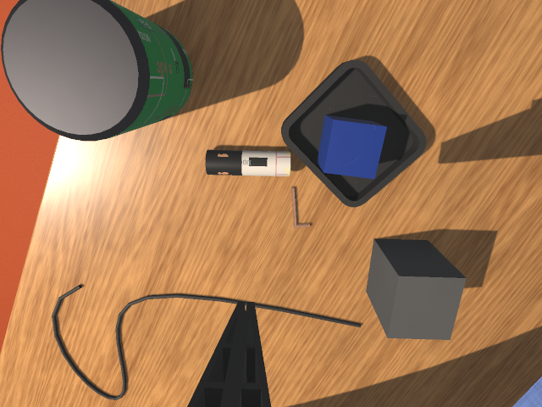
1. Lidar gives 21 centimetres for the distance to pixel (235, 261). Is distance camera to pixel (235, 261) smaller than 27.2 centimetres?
Yes
